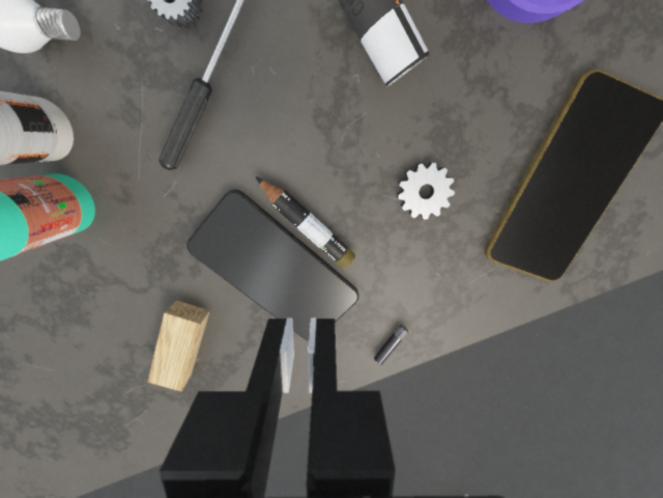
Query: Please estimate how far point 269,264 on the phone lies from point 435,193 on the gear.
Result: 150 millimetres
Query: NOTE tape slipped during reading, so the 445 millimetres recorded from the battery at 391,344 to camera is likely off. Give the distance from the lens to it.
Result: 298 millimetres
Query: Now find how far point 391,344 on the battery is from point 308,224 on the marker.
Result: 142 millimetres
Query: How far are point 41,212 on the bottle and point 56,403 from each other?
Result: 237 millimetres
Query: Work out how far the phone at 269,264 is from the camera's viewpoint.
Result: 271 millimetres
